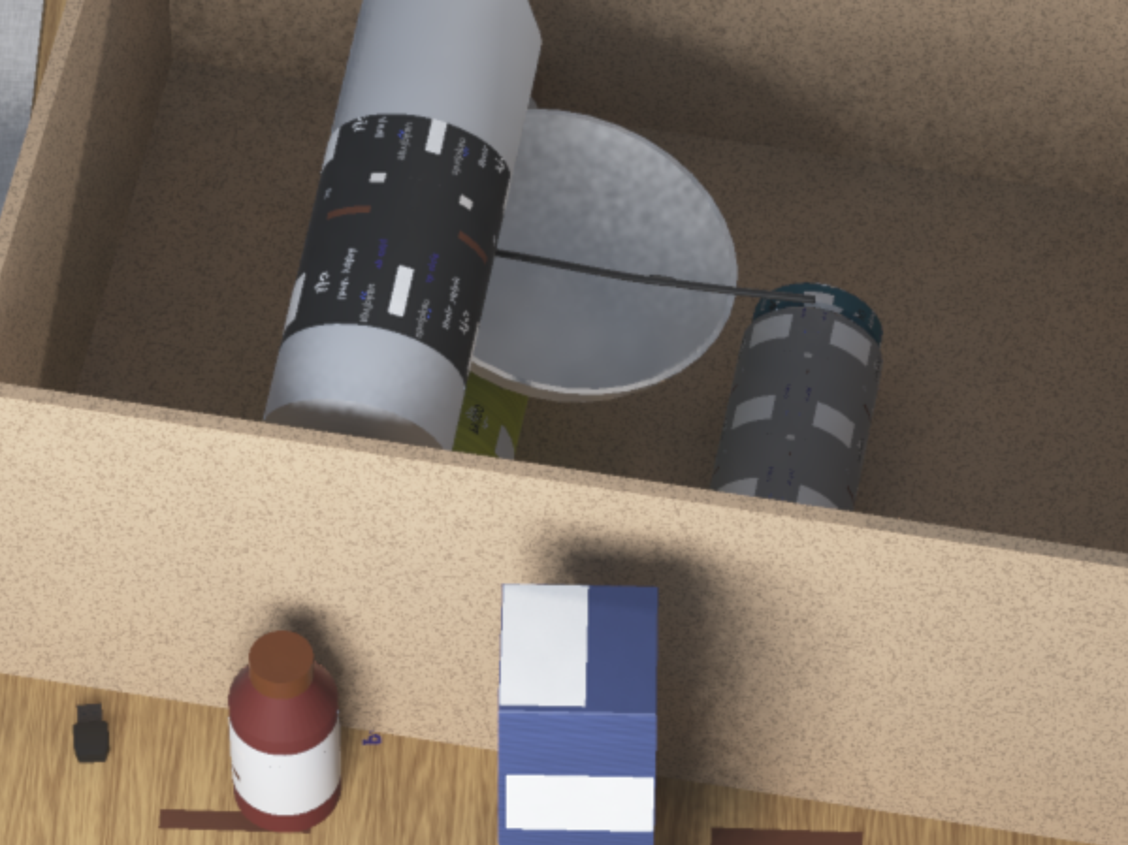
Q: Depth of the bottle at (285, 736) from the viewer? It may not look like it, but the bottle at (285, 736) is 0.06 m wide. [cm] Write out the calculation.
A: True span = 6.0 cm (as stated)
Opposite edges: (231, 734), (338, 729)
Apparent span = √((338 - 231)² + (734 - 729)²) = 107 px
Focal length ≈ 6800 px
Depth = focal length · true span / apparent span = 6800 · 6.0 / 107 = 381.3 cm
